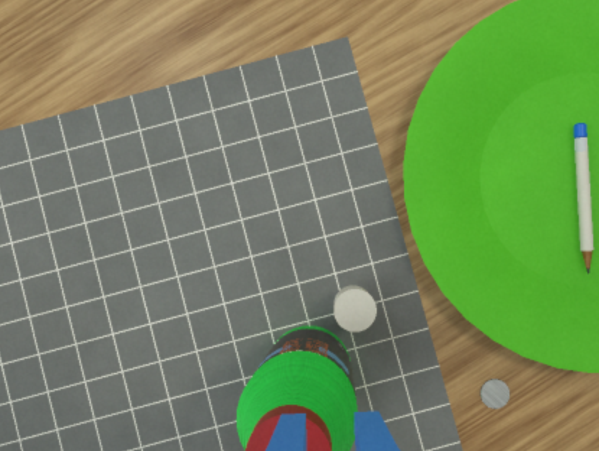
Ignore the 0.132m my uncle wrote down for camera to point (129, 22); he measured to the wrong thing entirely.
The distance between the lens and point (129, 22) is 0.377m.
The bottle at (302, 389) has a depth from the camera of 0.228m.
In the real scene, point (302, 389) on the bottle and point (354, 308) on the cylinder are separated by 0.099m, point to point.
